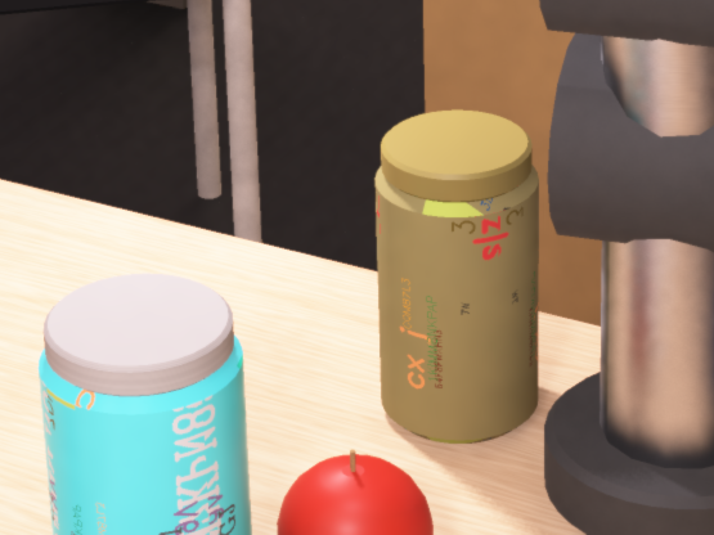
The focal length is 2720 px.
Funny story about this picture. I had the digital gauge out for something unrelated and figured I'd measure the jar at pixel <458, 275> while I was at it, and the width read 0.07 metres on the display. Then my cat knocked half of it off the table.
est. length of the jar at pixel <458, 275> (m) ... 0.15
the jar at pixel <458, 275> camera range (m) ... 1.18
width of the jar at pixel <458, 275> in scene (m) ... 0.07
